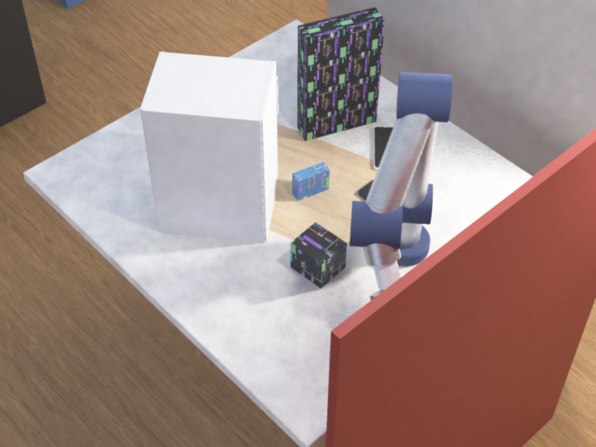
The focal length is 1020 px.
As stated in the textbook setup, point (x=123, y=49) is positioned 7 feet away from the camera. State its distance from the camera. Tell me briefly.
7 feet from the camera.
